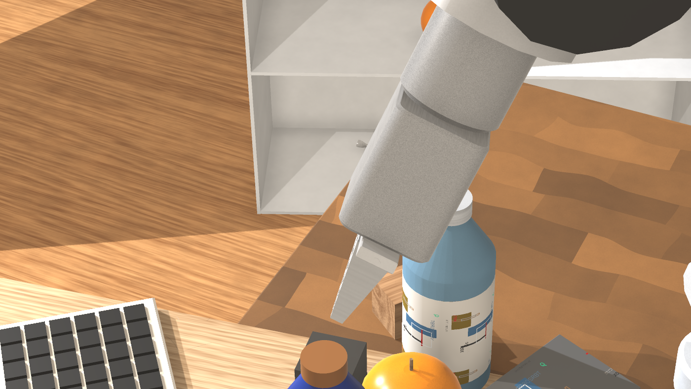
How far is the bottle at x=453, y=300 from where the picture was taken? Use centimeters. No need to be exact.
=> 112 centimeters
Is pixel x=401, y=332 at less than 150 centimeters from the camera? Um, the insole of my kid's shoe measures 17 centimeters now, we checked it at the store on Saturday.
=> yes
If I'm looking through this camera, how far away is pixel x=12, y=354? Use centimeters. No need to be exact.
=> 121 centimeters
